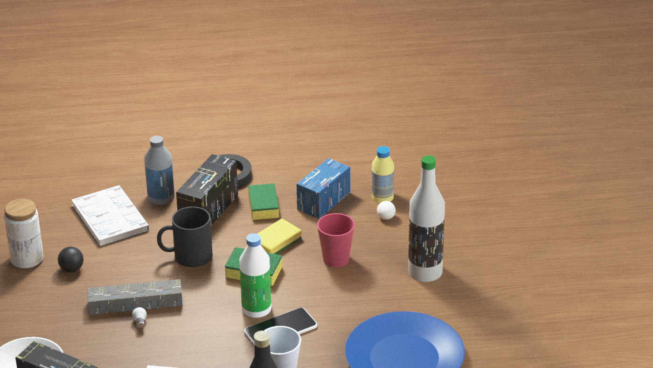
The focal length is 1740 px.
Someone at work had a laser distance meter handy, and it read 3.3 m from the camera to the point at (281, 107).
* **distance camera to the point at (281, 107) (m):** 3.3
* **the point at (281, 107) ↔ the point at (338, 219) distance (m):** 0.5
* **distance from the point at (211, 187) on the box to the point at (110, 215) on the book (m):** 0.2
